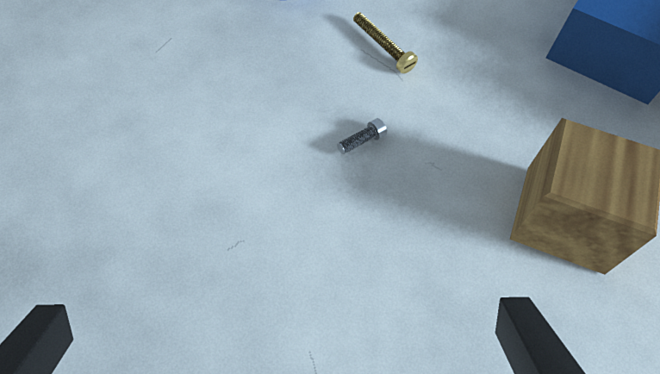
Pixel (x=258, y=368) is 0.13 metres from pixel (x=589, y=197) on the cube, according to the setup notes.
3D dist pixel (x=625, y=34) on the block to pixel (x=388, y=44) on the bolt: 0.106 metres.
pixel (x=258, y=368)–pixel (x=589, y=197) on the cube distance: 0.13 metres.
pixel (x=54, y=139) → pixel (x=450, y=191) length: 0.175 metres.
